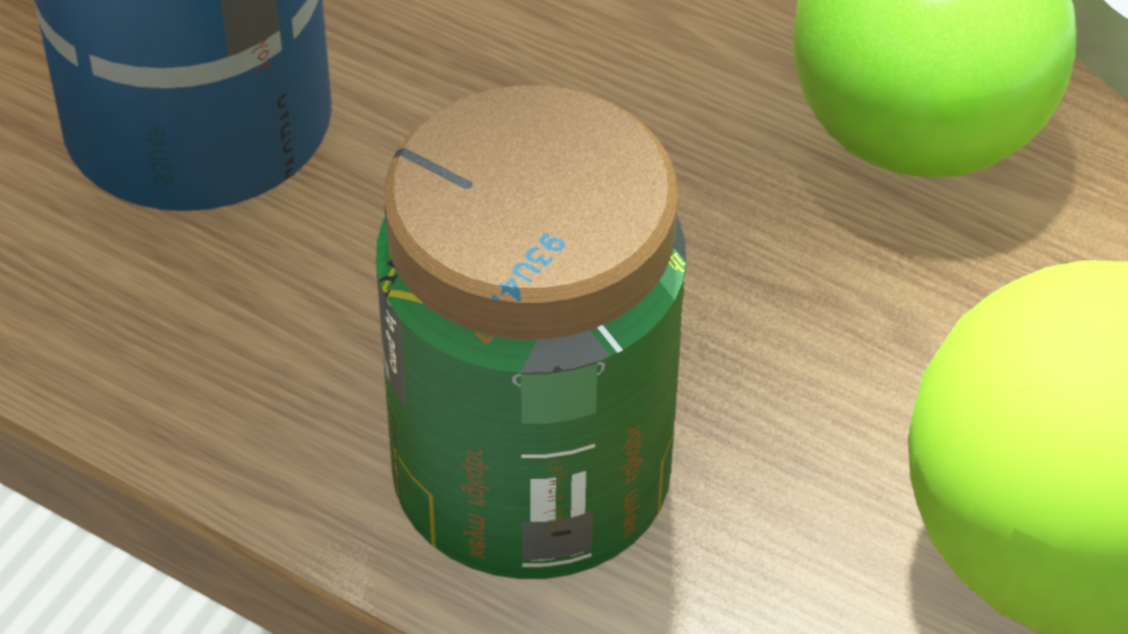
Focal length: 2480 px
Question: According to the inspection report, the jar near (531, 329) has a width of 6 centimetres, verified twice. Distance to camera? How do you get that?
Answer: Physical size ≈ 6.0 cm (from the question)
Endpoints: (381, 332), (680, 332)
Size in pixels = 680 - 381 = 299 px
Depth = focal length · physical size / size in pixels = 2480 · 6.0 / 299 = 49.8 cm
